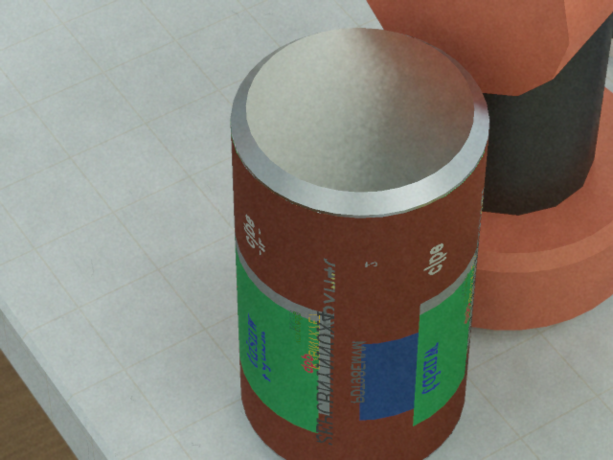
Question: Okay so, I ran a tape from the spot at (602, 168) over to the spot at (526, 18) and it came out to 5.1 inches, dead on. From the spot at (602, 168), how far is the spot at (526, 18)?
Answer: 5.1 inches

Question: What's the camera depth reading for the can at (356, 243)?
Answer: 26.3 inches

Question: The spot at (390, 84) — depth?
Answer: 27 inches

